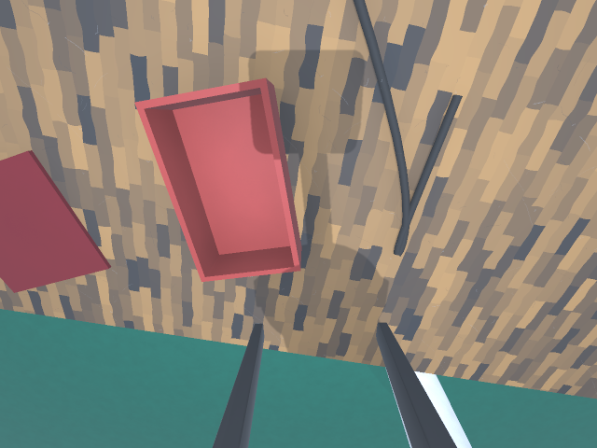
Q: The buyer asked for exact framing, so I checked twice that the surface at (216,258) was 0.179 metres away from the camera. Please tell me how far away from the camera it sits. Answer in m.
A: 0.179
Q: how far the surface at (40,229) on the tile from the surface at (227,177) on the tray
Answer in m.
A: 0.146
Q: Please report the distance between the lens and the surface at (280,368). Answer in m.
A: 1.31
